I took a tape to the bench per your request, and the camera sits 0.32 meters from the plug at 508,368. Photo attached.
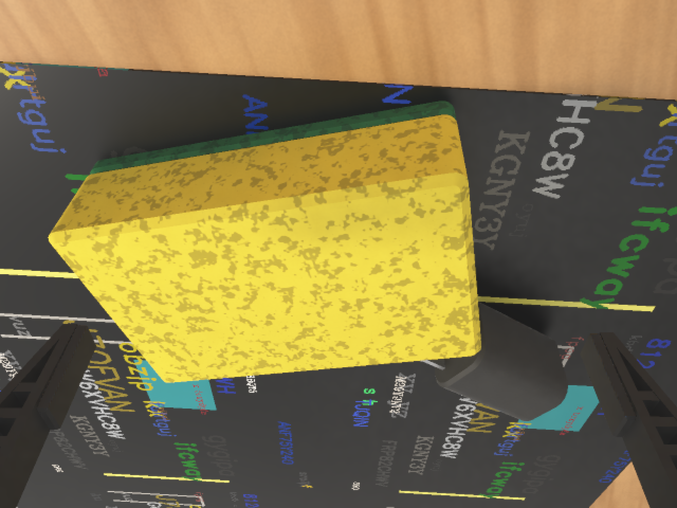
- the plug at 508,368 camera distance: 0.32 meters
